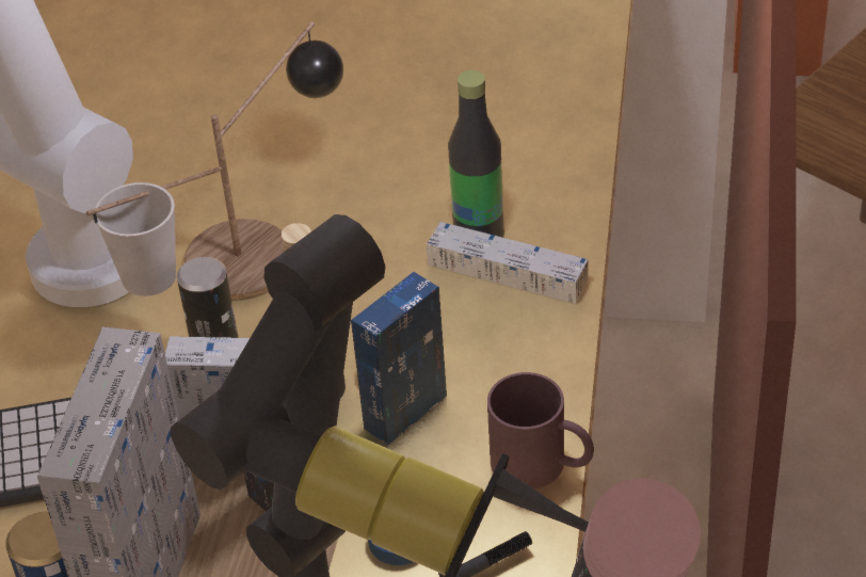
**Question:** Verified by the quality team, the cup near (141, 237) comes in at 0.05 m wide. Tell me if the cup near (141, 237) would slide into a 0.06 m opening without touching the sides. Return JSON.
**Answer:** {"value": true}

